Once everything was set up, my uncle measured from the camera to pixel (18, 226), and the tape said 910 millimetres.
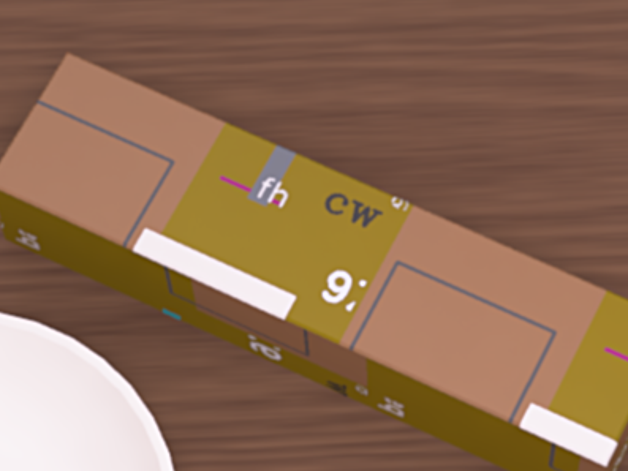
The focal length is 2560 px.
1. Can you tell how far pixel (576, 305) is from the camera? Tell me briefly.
Depth: 859 millimetres.
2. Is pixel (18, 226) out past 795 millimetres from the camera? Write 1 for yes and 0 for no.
1
